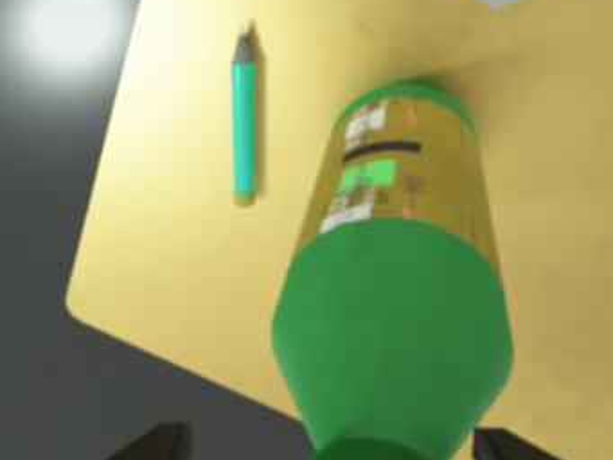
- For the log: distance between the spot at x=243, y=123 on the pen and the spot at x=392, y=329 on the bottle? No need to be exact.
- 6 inches
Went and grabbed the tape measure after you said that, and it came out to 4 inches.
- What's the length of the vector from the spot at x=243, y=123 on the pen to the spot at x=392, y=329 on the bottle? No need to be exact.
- 4 inches
